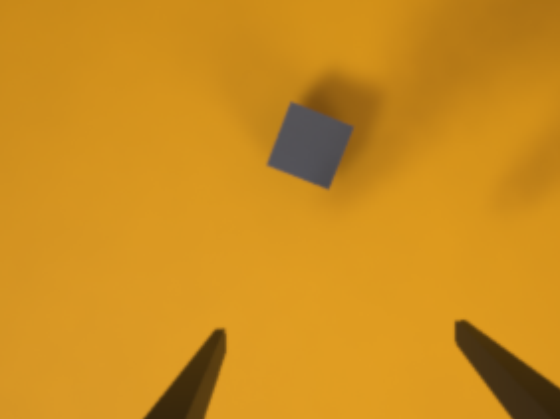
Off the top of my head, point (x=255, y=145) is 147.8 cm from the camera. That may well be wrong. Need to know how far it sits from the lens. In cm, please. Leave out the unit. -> 17.1
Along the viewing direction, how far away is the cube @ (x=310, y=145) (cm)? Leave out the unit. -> 14.8
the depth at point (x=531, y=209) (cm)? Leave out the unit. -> 16.6
